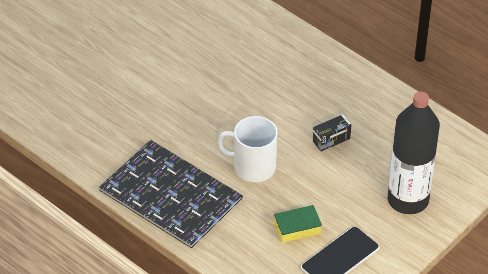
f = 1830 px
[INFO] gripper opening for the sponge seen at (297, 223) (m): 0.06
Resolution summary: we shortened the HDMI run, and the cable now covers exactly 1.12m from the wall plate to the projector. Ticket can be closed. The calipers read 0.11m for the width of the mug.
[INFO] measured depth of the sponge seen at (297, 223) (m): 3.83
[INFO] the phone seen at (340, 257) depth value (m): 3.81
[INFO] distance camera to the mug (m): 3.86
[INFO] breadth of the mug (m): 0.11
